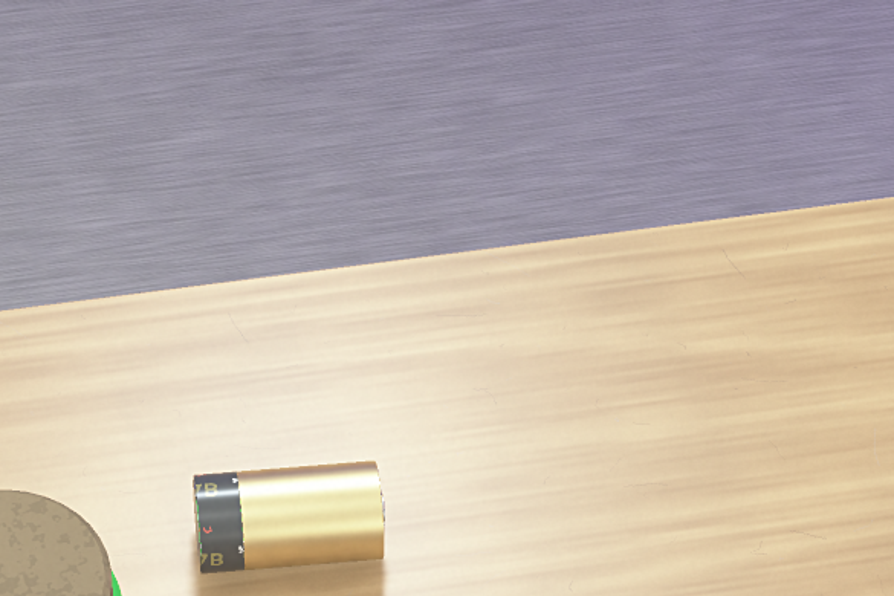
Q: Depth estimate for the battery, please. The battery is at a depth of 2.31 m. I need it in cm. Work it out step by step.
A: Distance ≈ 231.0 cm (given)
So the depth is 231.0 cm.
